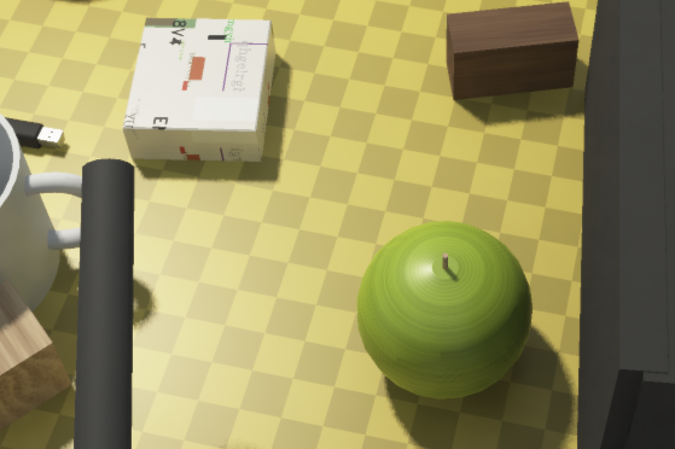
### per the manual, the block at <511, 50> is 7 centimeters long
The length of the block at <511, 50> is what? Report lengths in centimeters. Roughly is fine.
7

